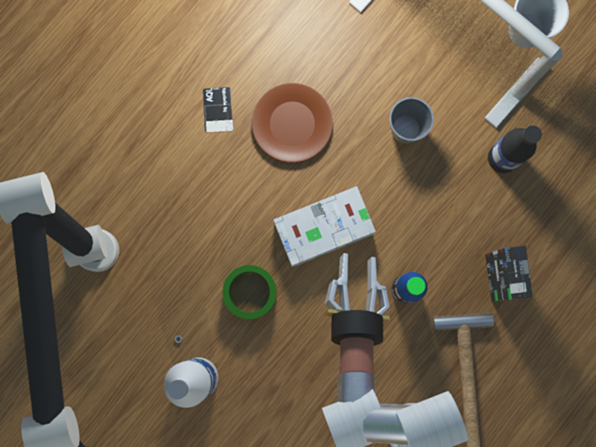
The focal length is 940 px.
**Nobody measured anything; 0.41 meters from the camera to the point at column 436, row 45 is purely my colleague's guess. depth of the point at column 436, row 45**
About 1.82 meters

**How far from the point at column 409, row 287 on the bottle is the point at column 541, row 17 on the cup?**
About 0.53 meters

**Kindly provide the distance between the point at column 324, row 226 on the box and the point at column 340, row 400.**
About 0.41 meters

